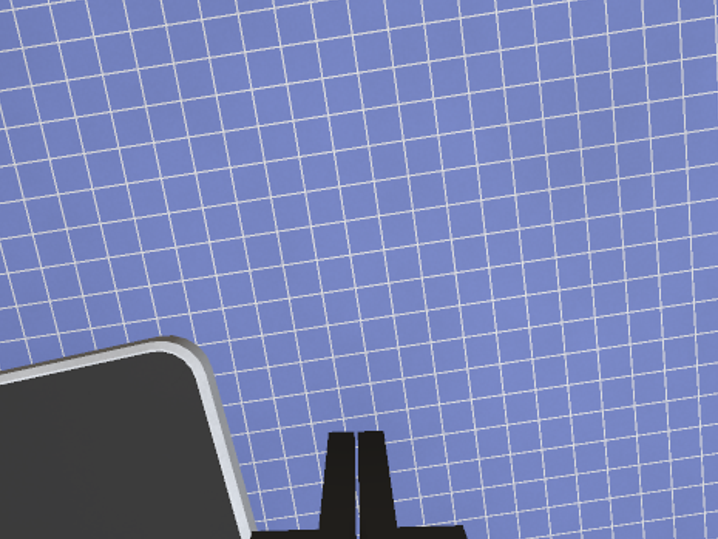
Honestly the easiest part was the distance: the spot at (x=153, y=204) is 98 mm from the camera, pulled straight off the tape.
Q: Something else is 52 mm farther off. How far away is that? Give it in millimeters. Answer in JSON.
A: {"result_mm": 150}
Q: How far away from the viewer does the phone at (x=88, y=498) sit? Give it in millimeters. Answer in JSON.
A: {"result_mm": 99}
